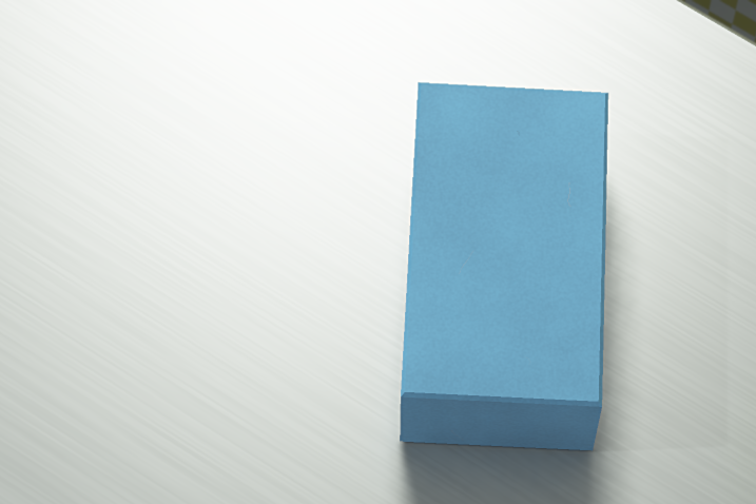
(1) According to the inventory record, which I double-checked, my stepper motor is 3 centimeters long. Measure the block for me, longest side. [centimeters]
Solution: About 8.4 centimeters
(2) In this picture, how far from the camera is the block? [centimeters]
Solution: About 57.4 centimeters
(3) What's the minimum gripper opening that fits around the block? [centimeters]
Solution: About 4.5 centimeters
